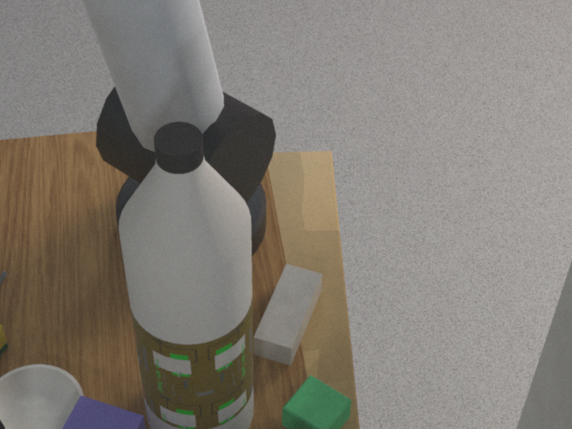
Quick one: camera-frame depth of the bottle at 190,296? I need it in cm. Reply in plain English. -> The bottle at 190,296 sits about 72.1cm away.
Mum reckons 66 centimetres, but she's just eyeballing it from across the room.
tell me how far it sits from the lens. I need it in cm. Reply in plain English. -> Somewhere near 72.1cm.
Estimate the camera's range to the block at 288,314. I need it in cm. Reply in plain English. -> The camera is 93.8cm from the block at 288,314.
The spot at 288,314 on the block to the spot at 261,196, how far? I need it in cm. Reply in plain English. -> Somewhere around 13.1cm.
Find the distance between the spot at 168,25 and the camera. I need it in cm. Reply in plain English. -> Approximately 77.8cm.
